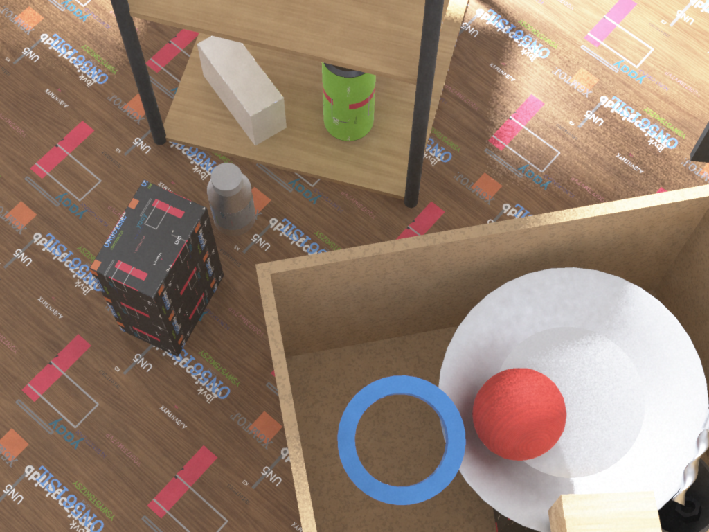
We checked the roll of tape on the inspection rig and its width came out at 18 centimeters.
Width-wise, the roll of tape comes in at 18 centimeters.
